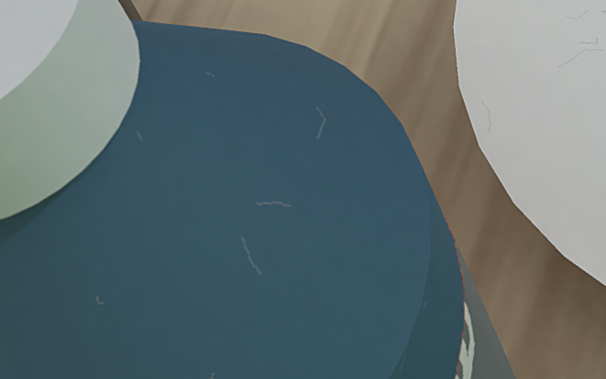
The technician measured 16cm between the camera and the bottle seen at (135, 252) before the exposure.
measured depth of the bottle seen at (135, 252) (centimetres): 16
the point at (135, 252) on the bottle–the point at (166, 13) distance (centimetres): 19.9
